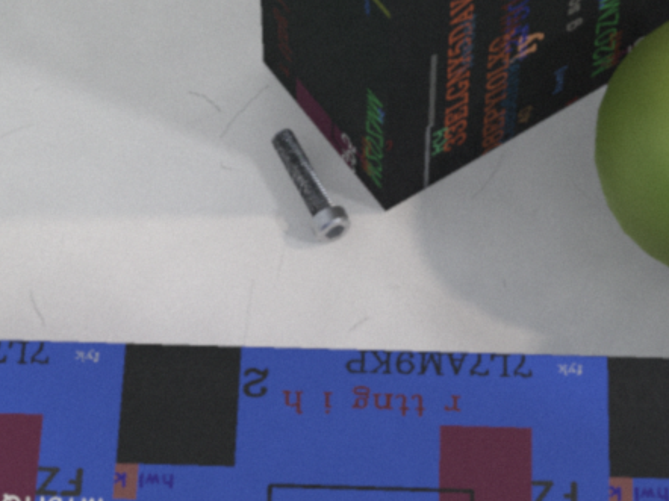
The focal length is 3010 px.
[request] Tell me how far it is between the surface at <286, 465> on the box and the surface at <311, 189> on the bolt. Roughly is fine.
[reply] 0.1 metres
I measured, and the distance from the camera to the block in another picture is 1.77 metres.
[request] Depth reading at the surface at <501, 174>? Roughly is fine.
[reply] 0.73 metres
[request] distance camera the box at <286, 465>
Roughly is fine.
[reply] 0.64 metres
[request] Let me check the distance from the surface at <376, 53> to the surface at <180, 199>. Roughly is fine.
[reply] 0.08 metres
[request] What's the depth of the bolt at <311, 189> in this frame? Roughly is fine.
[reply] 0.72 metres
